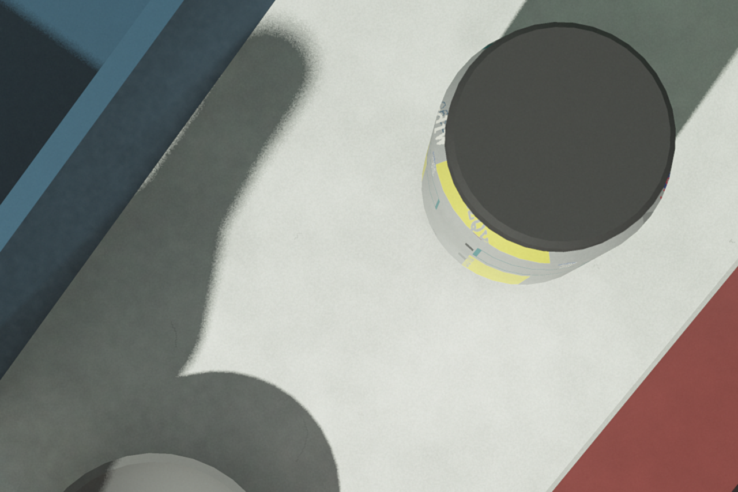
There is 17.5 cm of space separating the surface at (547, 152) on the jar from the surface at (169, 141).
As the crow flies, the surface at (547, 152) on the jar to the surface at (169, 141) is 17.5 cm.
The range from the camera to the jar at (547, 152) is 46.6 cm.
